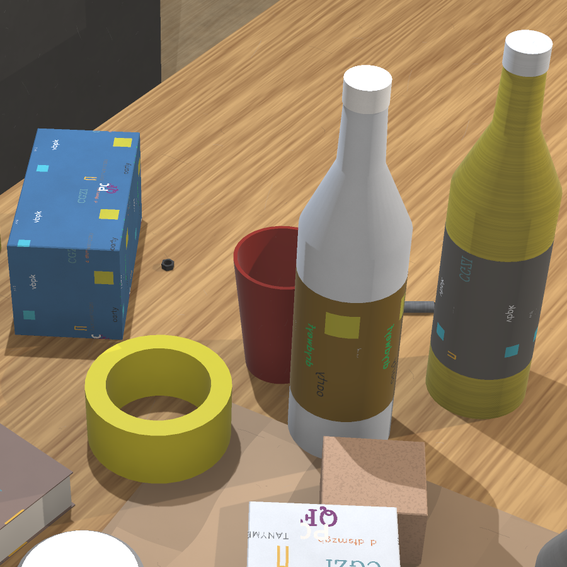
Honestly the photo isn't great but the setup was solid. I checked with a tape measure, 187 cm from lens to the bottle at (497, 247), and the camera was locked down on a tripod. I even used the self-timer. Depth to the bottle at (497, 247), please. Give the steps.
Depth = 187.0 cm, as given
So the depth is 187.0 cm.
